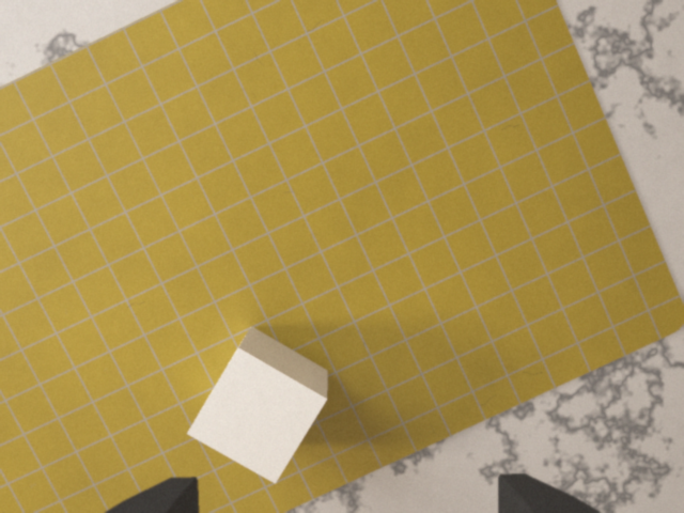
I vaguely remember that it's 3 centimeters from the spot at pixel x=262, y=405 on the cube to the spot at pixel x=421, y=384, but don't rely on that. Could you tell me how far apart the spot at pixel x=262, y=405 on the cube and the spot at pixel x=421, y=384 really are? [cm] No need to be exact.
7 centimeters
